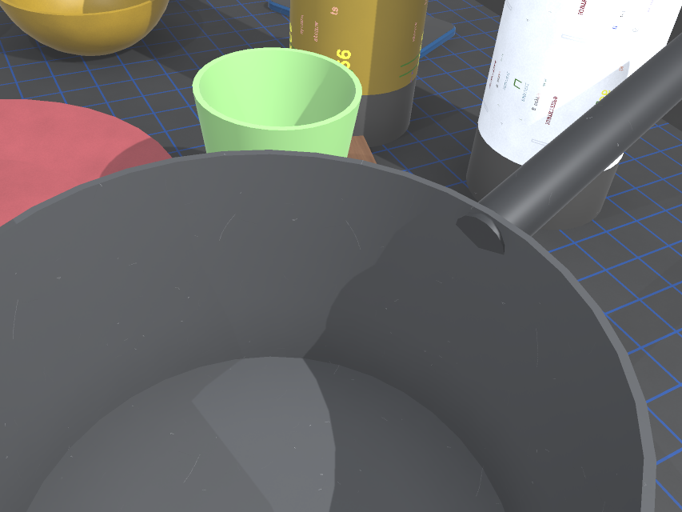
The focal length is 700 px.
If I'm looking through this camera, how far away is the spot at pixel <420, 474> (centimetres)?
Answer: roughly 29cm
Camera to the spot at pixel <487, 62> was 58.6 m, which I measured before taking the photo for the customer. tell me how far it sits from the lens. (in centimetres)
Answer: Roughly 58.6cm. The 58.6 m figure must have the wrong number or unit.
